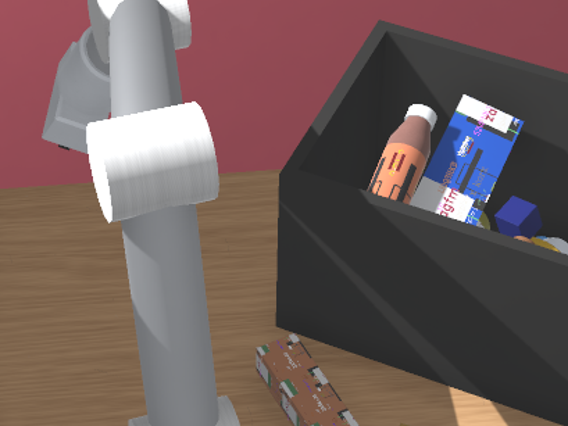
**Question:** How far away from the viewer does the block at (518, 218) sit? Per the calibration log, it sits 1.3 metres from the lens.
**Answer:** 1.3 metres.

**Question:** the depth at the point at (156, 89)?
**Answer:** 1.05 metres.

